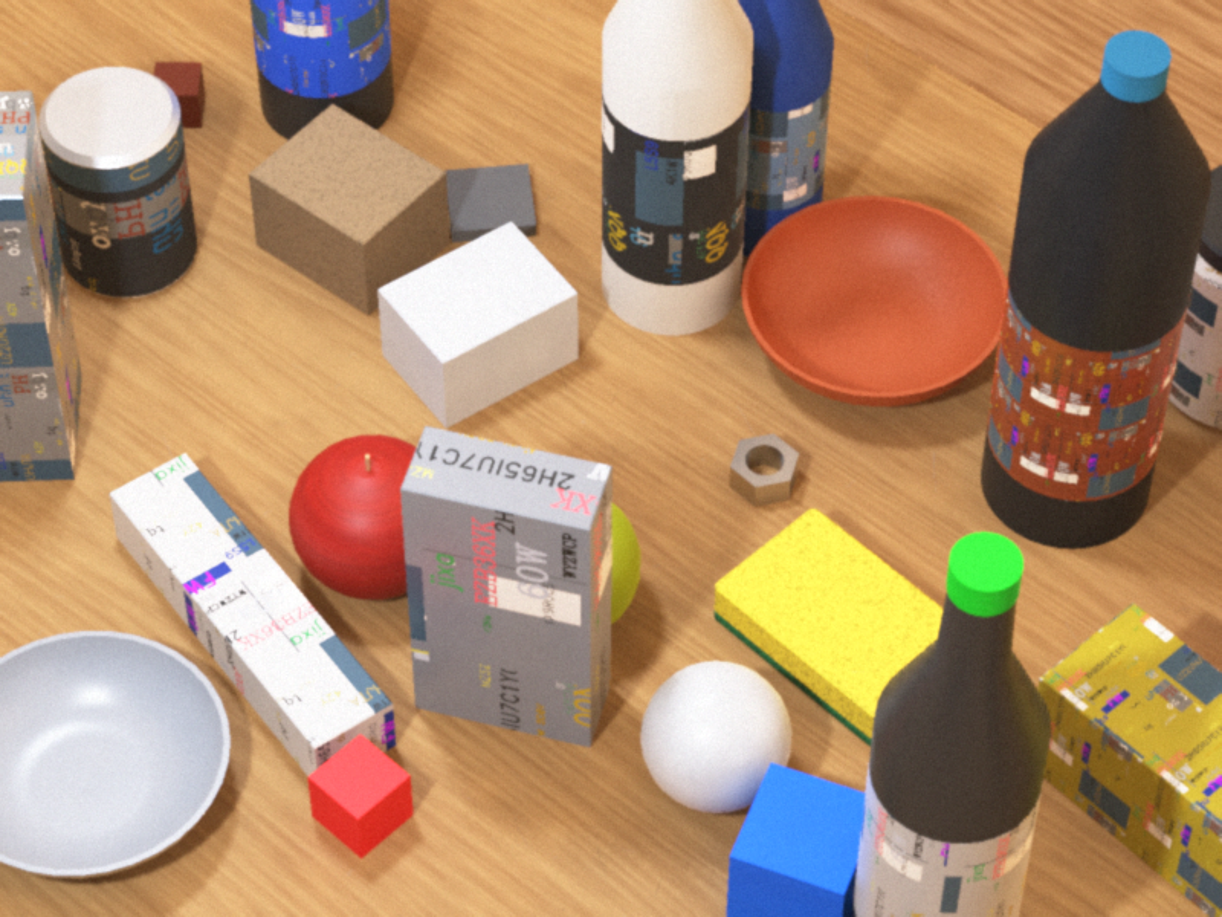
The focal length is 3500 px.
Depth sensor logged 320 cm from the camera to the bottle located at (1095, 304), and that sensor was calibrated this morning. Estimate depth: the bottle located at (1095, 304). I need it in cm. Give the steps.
Distance from the camera = 320.0 cm, as given
So the depth is 320.0 cm.
